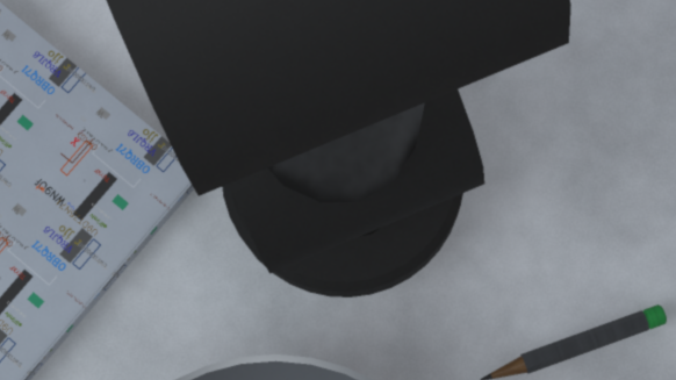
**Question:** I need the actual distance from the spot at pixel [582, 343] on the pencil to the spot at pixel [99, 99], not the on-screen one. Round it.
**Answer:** approx. 25 centimetres

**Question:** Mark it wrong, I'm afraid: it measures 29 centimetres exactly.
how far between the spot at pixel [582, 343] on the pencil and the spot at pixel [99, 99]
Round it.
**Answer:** 29 centimetres

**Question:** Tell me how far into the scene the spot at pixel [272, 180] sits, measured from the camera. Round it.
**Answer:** approx. 65 centimetres

